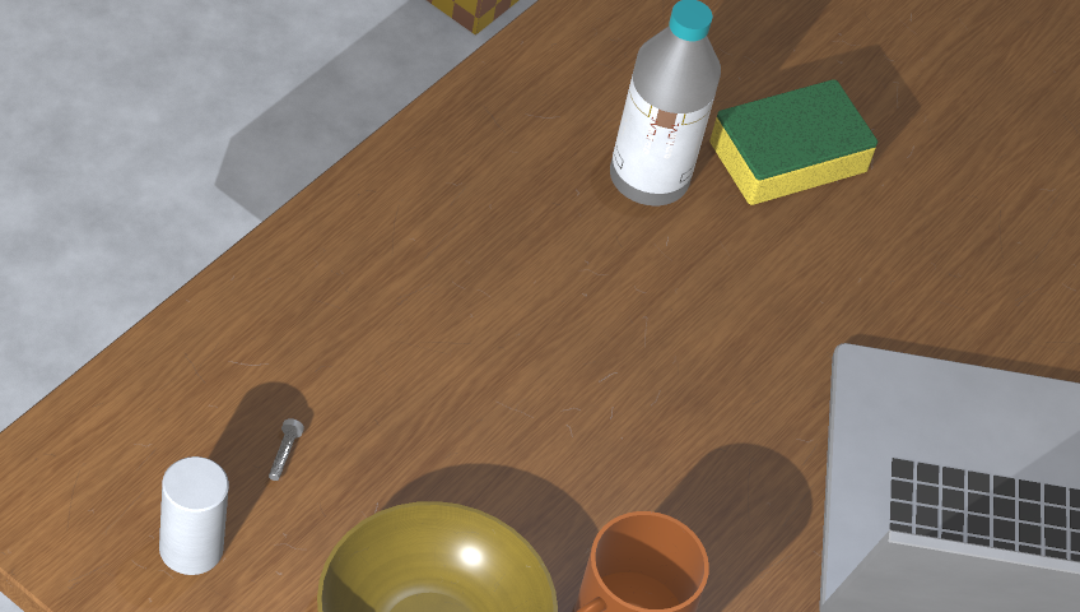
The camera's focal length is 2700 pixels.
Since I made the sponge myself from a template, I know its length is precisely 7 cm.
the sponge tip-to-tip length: 7 cm
